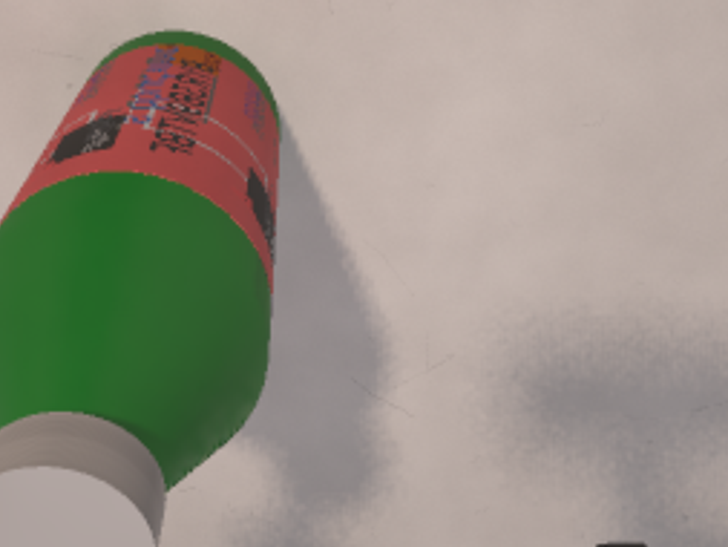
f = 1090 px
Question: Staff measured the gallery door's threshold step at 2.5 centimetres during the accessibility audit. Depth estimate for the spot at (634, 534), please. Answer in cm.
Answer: Seen from the camera, the spot at (634, 534) lies at a depth of 39.4 cm.

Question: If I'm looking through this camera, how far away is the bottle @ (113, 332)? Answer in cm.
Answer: The bottle @ (113, 332) is at a depth of 17.7 cm.

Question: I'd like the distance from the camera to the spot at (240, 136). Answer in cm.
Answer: The spot at (240, 136) is at a depth of 25.2 cm.

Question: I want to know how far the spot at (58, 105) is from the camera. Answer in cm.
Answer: The distance between the lens and the spot at (58, 105) is 31.1 cm.

